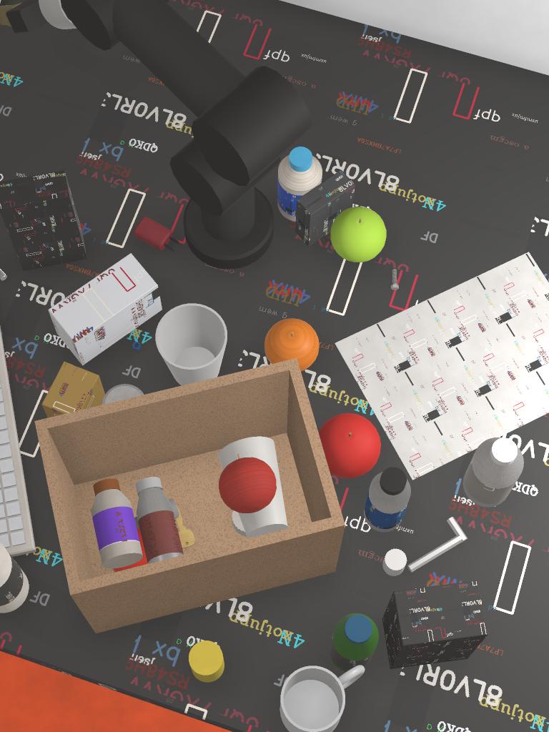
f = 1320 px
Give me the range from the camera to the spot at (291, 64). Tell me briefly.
In camera coordinates, the spot at (291, 64) has a depth of 6.2 feet.
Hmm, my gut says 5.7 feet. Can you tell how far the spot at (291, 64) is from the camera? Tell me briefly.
The z-distance from the camera to the spot at (291, 64) is 6.2 feet.
